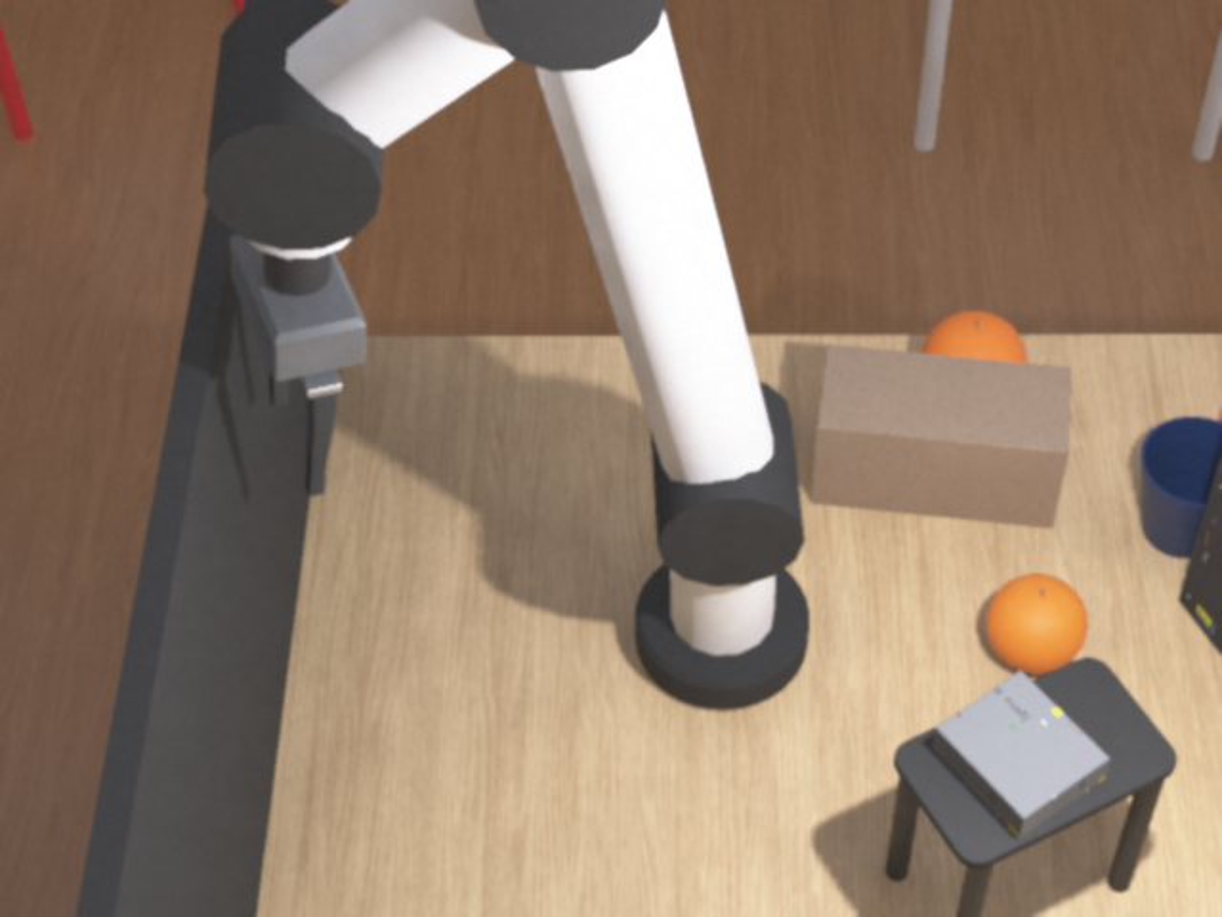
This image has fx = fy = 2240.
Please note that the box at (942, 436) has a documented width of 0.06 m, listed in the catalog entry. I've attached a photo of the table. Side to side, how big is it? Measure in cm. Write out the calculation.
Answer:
Physical span = 6.0 cm (from the question)
There's nothing to calculate: the width is 6.0 cm.
